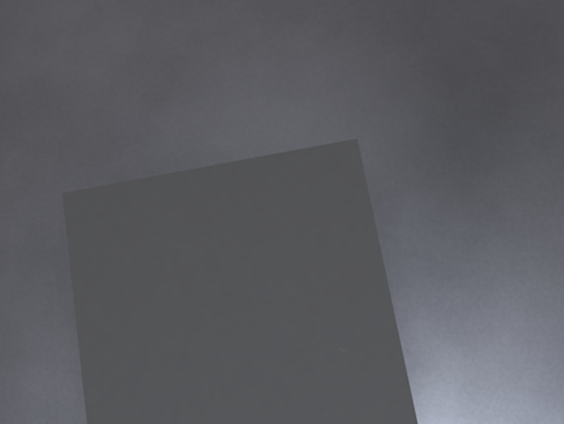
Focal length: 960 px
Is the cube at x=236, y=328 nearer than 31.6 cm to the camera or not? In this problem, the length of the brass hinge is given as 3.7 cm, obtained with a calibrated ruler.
Yes
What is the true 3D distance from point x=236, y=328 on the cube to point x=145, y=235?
About 2.7 cm
